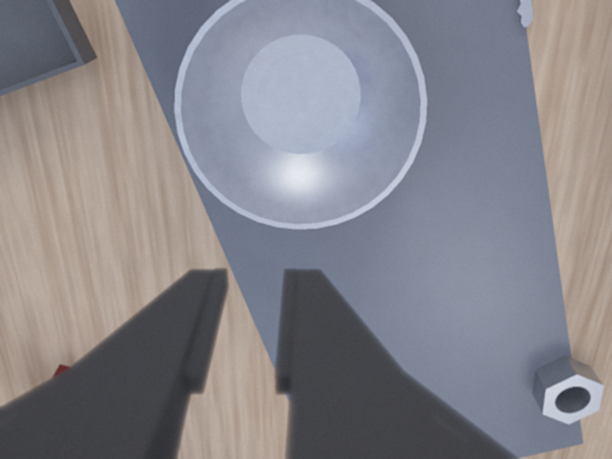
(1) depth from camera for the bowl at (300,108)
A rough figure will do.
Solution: Roughly 0.32 m
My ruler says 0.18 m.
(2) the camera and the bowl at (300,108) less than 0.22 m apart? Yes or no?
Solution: Yes
